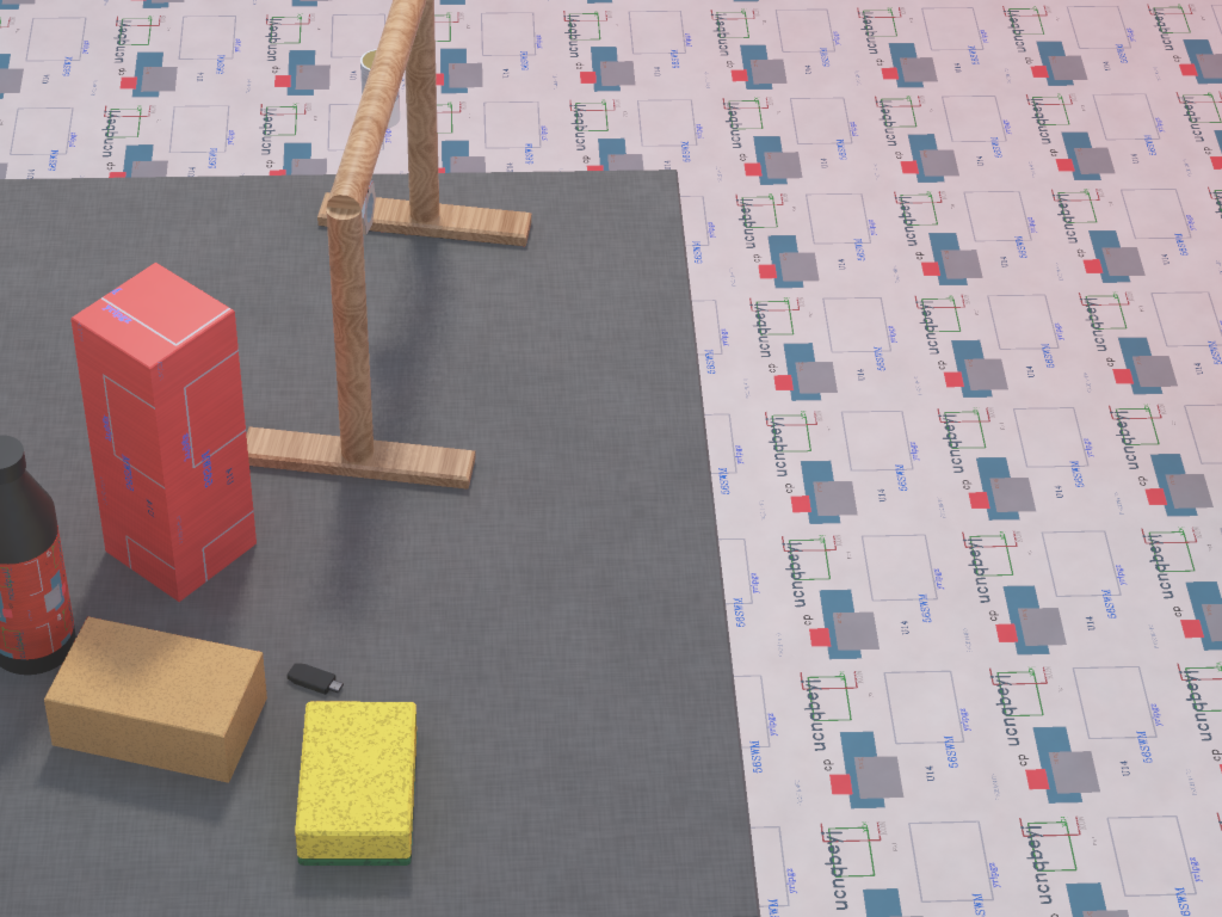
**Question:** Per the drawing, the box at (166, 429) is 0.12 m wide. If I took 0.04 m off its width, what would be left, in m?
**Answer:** 0.08

